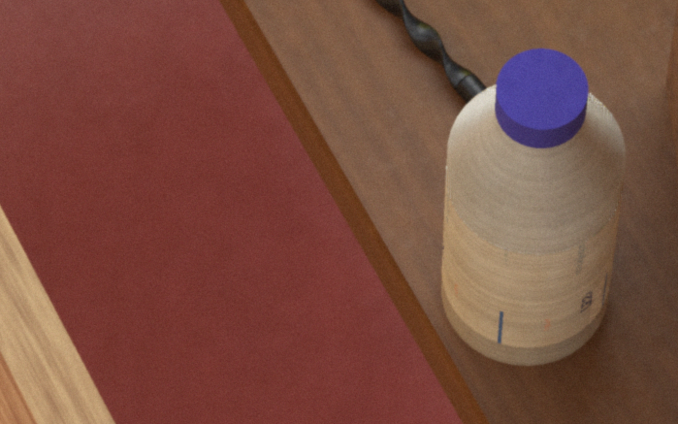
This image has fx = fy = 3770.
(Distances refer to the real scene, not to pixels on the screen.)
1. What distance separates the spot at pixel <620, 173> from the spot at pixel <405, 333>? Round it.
~1.1 m
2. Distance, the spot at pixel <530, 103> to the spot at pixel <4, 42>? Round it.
~1.3 m
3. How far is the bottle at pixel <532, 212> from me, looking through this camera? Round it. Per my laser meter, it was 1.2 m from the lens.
1.2 m
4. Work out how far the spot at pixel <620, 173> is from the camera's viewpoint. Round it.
~1.2 m
